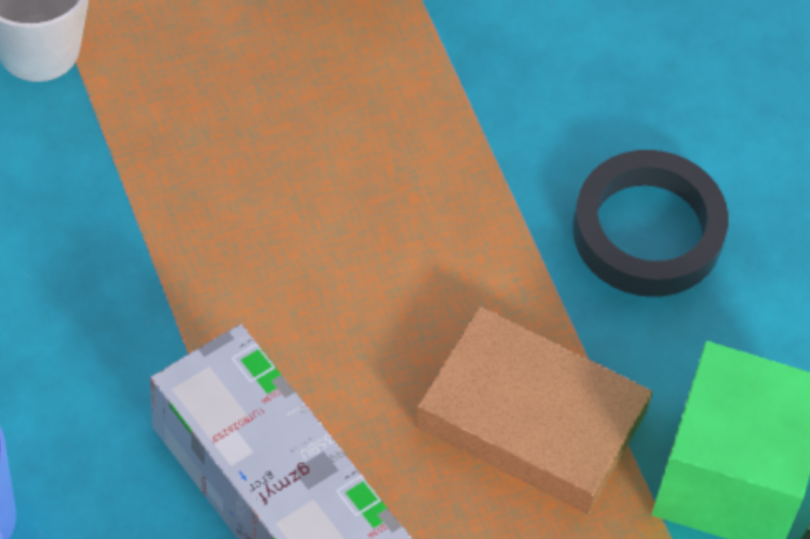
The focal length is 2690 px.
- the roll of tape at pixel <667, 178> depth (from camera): 188 centimeters.
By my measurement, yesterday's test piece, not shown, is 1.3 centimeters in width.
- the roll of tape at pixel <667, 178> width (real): 10 centimeters.
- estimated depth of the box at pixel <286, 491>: 169 centimeters.
